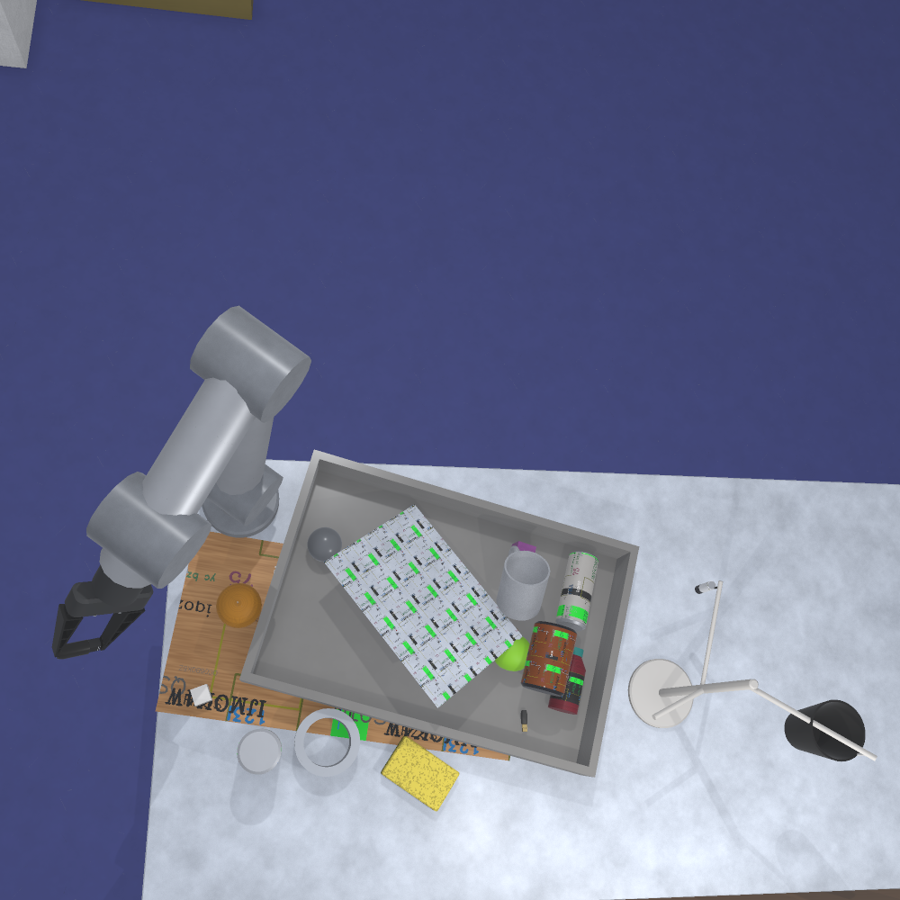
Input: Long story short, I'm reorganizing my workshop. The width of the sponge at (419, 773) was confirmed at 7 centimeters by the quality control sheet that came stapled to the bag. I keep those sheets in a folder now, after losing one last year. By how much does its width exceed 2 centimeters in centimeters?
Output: 5 centimeters
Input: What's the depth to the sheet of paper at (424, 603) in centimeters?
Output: 151 centimeters
